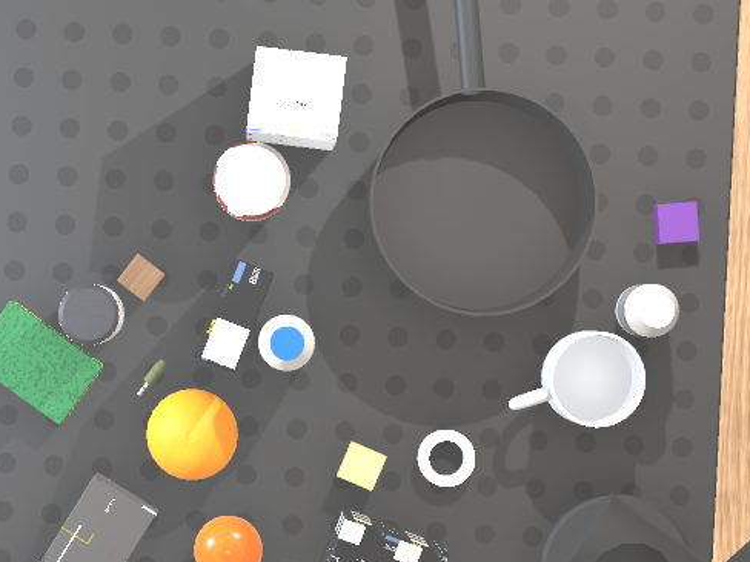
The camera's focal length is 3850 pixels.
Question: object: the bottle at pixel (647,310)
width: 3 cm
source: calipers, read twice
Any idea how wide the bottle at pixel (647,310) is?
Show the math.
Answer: Physical size ≈ 3.0 cm (given)
So the width is 3.0 cm.
